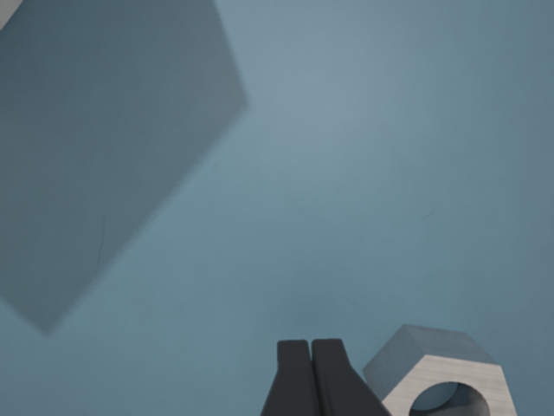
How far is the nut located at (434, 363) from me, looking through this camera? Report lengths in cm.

11

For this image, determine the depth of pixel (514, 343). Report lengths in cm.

13

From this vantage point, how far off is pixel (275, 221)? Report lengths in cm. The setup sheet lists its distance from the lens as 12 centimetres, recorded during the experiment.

12

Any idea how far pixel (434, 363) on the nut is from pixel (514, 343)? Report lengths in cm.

4

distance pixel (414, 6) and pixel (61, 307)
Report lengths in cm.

14.6

